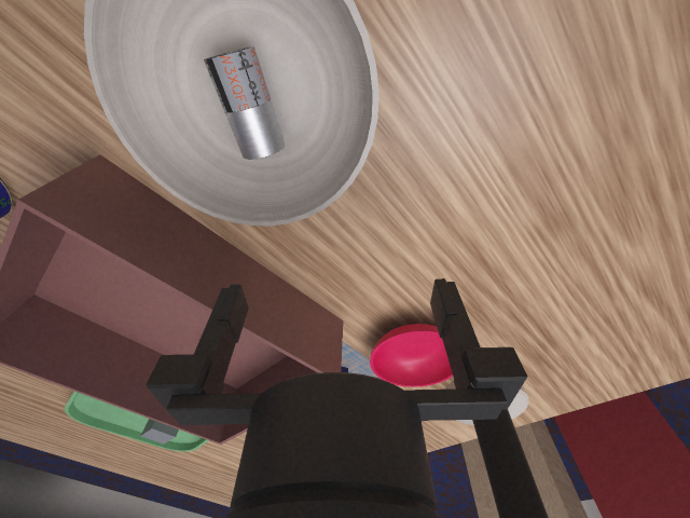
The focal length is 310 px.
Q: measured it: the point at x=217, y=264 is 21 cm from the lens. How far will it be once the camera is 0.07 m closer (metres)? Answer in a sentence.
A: Going by the figure you gave, it's 0.14 m.
